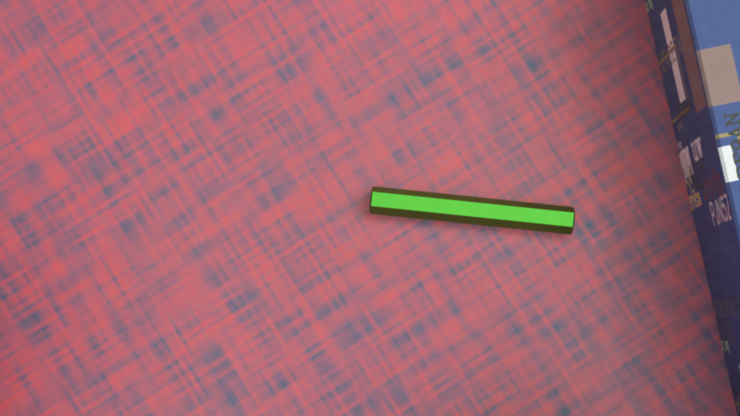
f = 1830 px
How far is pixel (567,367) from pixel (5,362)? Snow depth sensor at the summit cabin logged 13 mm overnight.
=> 157 mm
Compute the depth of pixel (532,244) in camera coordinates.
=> Roughly 516 mm from the viewpoint.
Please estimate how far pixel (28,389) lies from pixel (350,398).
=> ~90 mm
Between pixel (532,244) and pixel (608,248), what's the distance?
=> About 21 mm apart.
